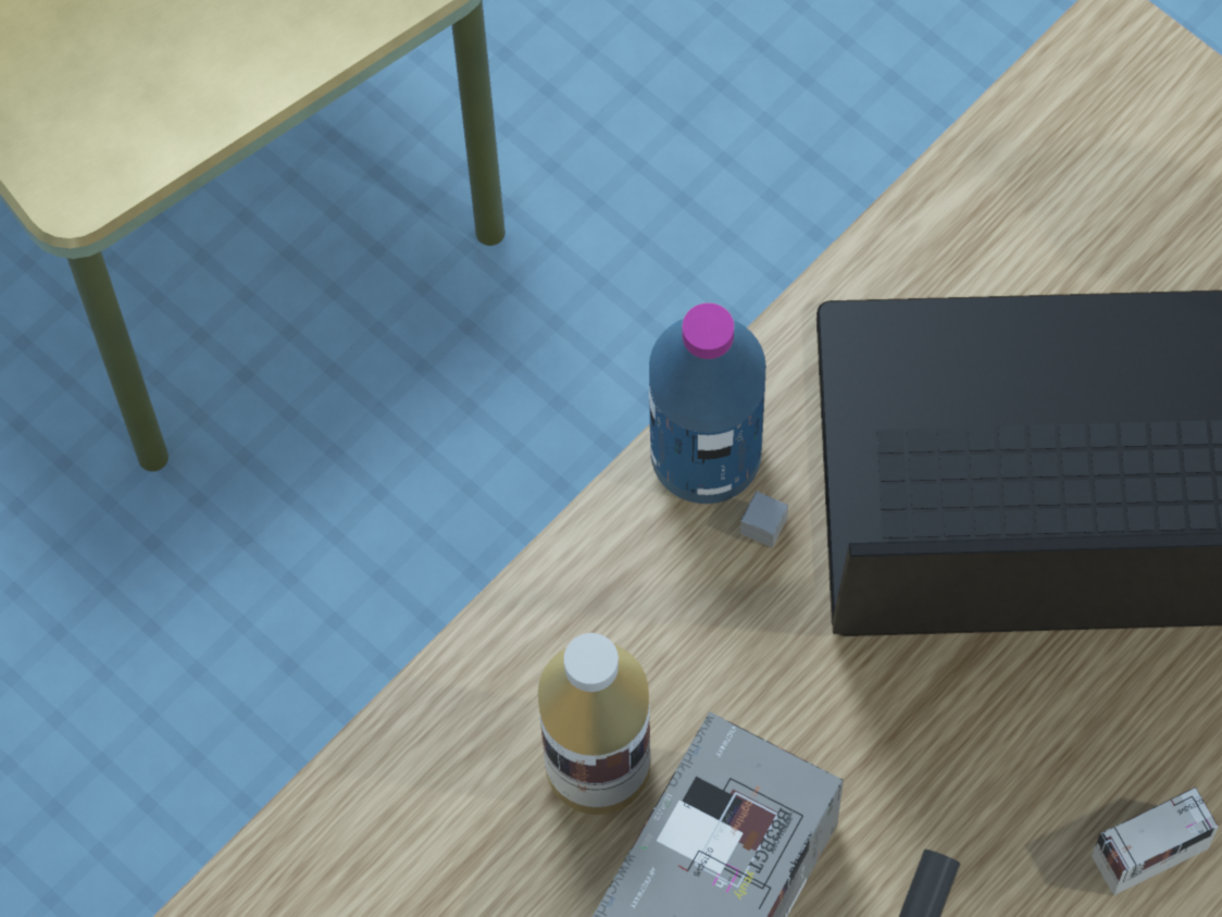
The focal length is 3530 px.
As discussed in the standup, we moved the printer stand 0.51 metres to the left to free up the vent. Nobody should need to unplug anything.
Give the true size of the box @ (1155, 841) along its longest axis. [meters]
approx. 0.07 metres
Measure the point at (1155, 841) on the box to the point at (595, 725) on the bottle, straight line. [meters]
approx. 0.34 metres
